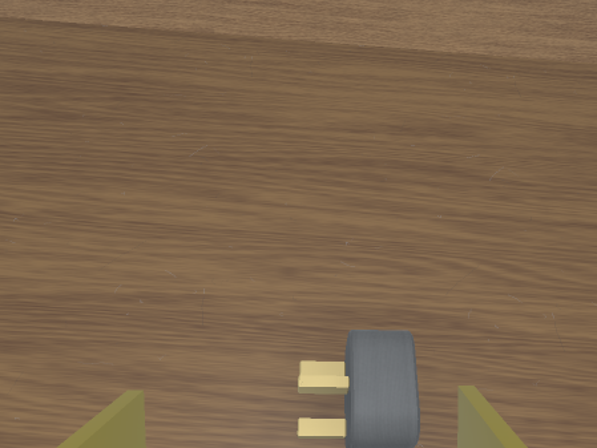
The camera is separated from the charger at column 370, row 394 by 17cm.
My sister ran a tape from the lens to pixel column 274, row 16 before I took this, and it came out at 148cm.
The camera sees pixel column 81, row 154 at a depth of 28cm.
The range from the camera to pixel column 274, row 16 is 148cm.
